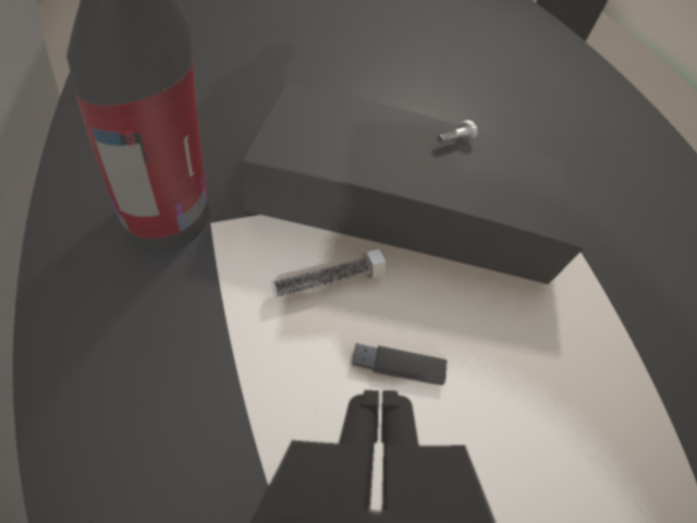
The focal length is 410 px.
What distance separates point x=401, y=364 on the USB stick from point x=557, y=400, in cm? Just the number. 10.4
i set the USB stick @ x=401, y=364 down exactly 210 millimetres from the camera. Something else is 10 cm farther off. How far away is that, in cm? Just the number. 31
